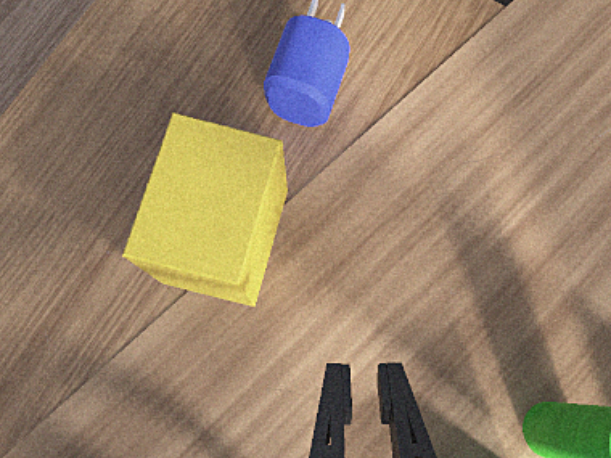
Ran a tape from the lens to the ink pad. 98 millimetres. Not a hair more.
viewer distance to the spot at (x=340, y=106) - 235 millimetres.
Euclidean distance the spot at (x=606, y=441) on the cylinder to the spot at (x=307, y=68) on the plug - 174 millimetres.
